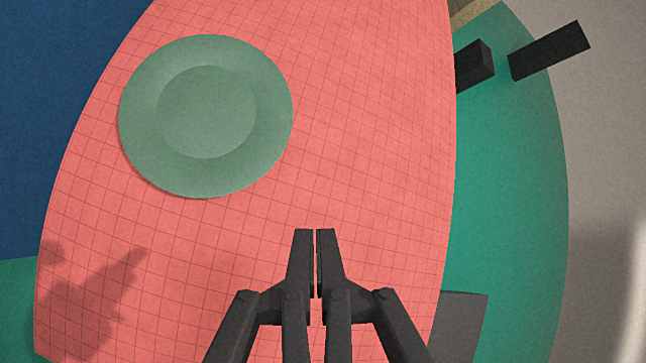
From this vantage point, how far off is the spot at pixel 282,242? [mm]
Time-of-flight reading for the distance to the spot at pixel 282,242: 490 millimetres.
490
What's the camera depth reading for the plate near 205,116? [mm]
461
